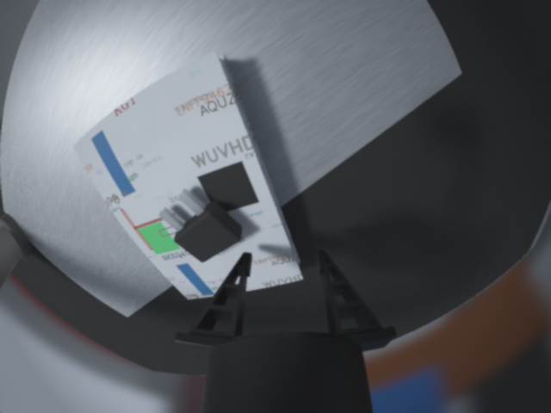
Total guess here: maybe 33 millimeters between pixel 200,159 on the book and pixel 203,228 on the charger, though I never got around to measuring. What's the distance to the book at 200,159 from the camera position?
116 millimeters
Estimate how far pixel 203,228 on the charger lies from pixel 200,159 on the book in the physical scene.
42 millimeters
